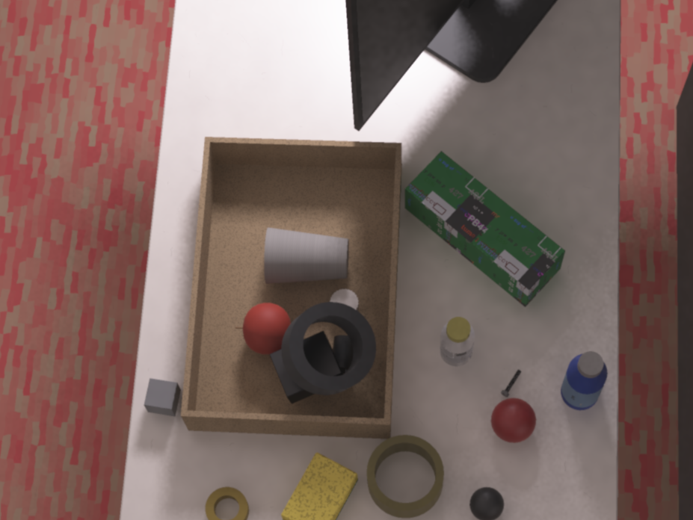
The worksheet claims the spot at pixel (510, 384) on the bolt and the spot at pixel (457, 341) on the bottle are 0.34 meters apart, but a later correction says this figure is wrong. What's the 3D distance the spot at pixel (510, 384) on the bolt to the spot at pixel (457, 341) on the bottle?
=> Approximately 0.11 meters
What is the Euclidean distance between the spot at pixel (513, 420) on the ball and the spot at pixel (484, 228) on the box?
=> Approximately 0.25 meters
